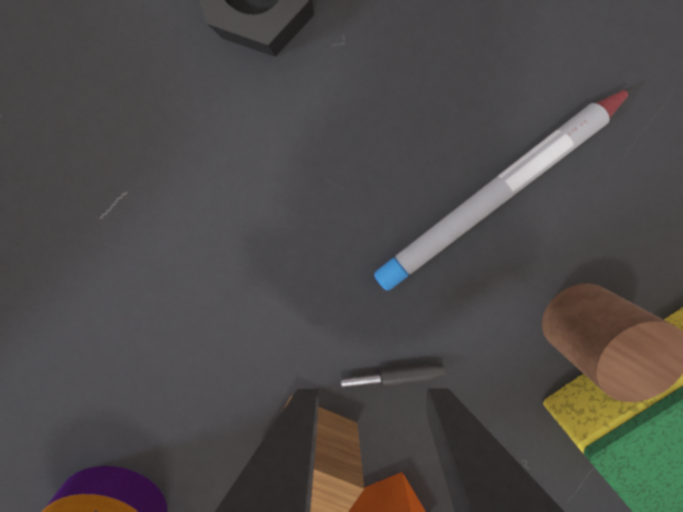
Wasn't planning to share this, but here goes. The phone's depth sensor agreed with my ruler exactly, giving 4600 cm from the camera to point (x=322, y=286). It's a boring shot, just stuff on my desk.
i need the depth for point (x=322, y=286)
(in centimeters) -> It looks closer to 15.3 cm, so I'd double-check that 4600 cm.
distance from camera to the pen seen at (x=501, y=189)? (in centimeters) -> 13.4 cm
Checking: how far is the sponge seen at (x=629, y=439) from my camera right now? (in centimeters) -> 13.8 cm
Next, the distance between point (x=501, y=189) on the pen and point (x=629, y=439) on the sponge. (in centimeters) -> 10.6 cm
